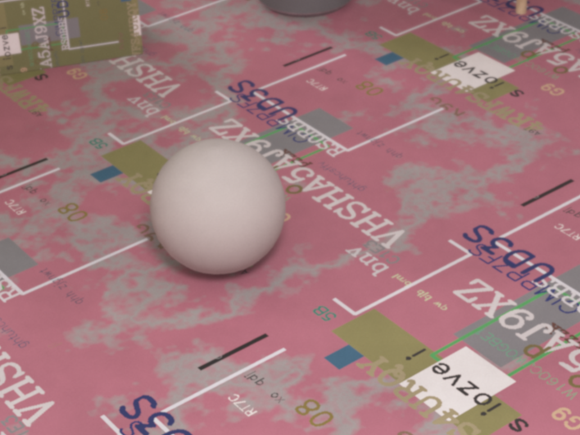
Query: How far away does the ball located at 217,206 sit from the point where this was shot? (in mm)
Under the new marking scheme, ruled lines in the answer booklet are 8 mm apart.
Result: 672 mm
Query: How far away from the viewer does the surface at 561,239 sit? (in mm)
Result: 731 mm
